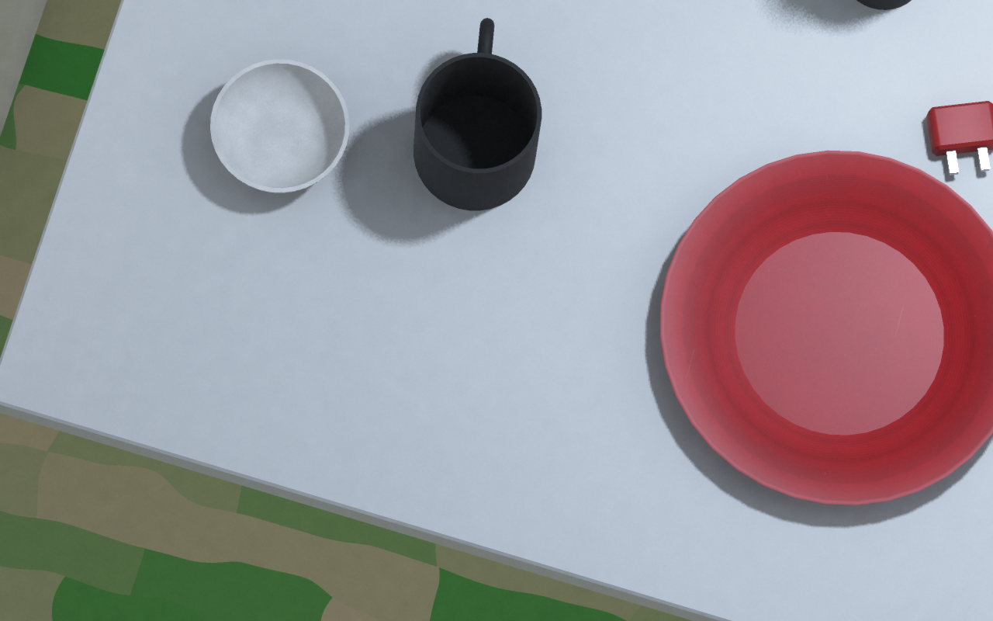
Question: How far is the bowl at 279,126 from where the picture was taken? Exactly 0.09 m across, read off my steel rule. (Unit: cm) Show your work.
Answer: Actual size = 9.0 cm (given)
Endpoints: (231, 173), (327, 77)
Apparent size = √((327 - 231)² + (173 - 77)²) = 136 px
Focal length ≈ 4430 px
Depth = focal length × actual size / apparent size = 4430 × 9.0 / 136 = 293.2 cm
